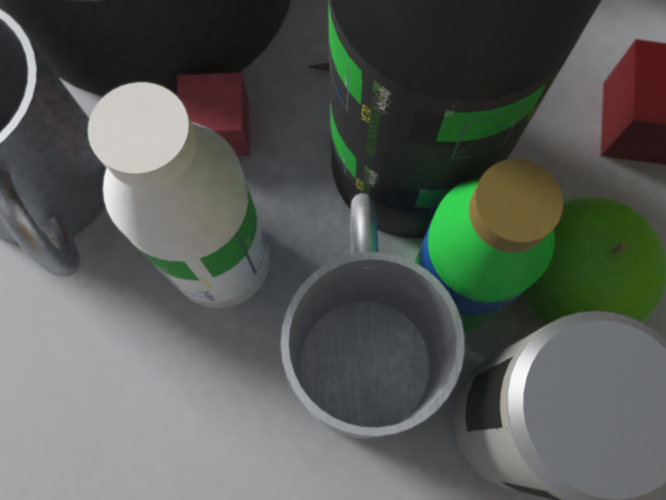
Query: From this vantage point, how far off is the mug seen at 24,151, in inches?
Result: around 11.5 inches
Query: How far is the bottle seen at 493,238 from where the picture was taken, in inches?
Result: around 9.4 inches
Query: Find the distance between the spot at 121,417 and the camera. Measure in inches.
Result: around 13.8 inches
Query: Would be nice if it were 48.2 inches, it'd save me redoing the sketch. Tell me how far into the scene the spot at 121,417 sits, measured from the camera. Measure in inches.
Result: around 13.8 inches
